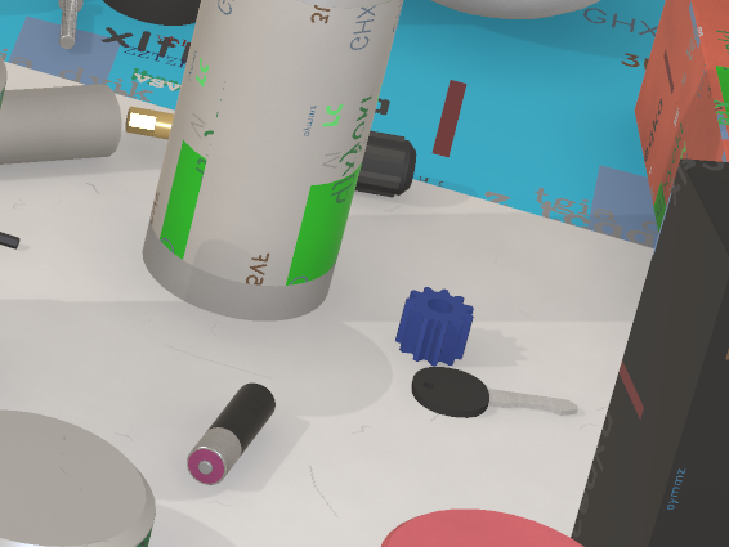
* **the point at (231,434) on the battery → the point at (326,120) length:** 0.4 feet
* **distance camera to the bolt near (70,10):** 6.9 feet
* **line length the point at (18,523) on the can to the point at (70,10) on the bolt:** 1.3 feet
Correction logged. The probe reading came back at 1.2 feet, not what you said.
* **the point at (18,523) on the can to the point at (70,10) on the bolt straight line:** 1.2 feet
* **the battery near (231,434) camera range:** 5.6 feet
